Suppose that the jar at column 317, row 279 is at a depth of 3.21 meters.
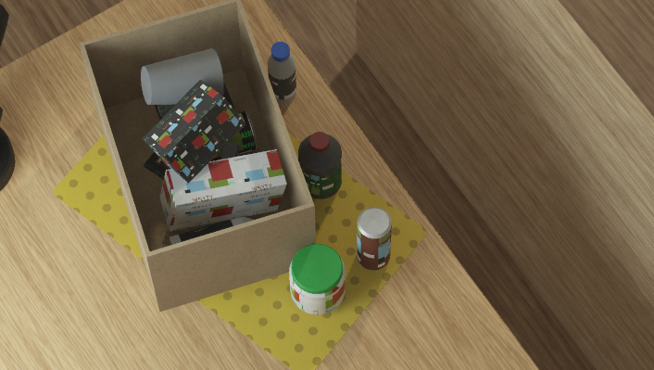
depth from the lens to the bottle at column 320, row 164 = 3.28 meters
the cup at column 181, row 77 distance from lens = 3.2 meters
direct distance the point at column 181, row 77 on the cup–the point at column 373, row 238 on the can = 0.42 meters
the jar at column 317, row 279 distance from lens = 3.21 meters
